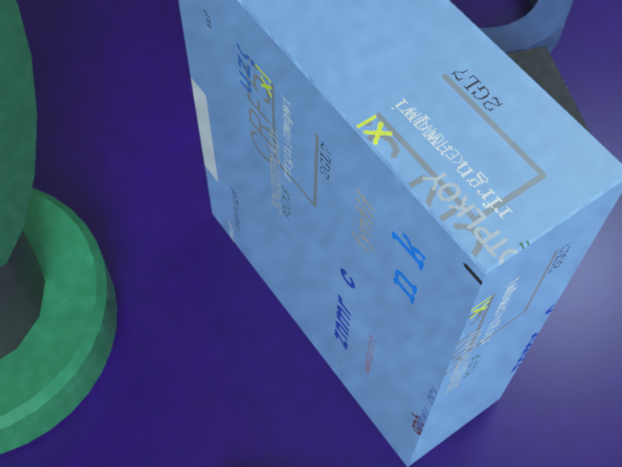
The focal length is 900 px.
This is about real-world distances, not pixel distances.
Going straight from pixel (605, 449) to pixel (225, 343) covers 0.19 metres.
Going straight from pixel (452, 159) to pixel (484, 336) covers 0.07 metres.
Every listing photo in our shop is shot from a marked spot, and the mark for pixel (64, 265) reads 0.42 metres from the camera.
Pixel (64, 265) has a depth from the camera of 0.42 metres.
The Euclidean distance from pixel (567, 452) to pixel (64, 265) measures 0.25 metres.
